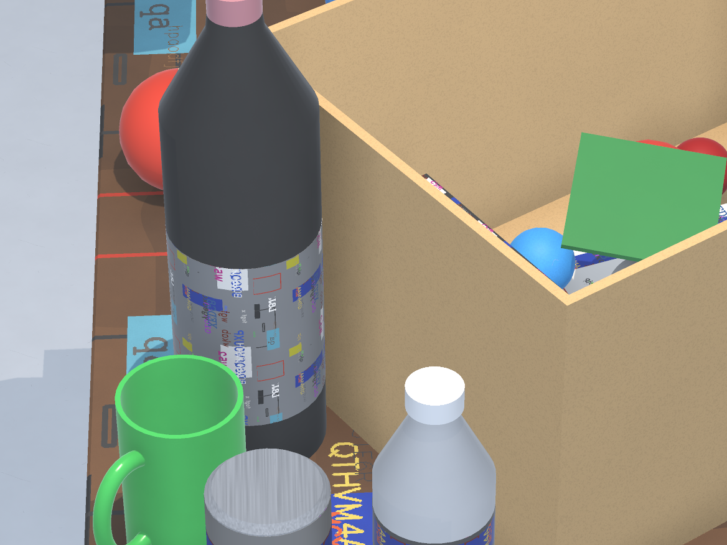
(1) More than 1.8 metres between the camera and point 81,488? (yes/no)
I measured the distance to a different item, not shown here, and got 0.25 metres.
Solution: Yes.
